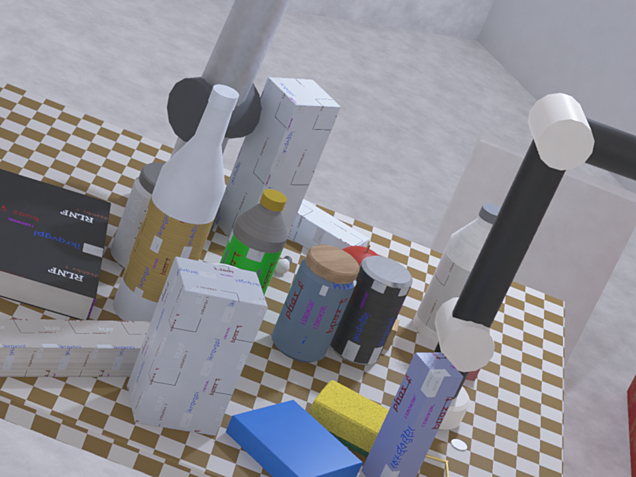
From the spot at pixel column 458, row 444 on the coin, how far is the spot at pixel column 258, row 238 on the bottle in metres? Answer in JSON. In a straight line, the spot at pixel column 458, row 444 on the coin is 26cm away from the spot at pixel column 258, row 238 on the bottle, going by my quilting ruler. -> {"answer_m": 0.26}
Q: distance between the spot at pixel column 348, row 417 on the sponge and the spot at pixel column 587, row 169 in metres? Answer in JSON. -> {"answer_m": 2.43}
